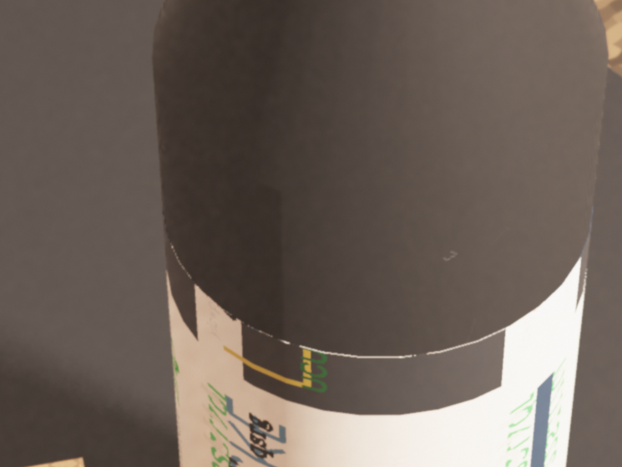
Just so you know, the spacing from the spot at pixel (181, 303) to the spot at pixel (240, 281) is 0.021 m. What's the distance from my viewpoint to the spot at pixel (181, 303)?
0.337 m

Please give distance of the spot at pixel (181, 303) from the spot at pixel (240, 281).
0.021 m

